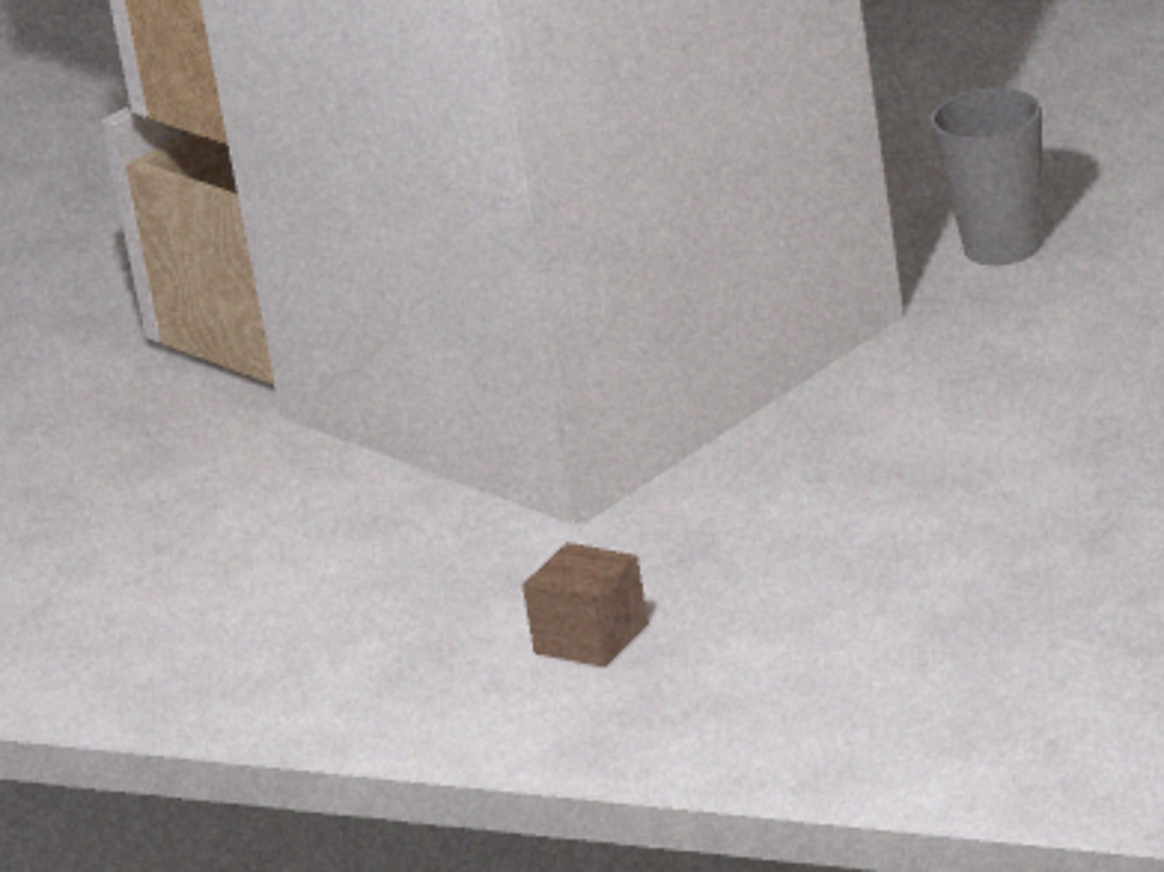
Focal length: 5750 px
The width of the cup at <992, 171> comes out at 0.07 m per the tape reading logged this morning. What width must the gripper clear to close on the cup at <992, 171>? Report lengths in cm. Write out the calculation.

Physical span ≈ 7.0 cm (your figure)
So the width is 7.0 cm.
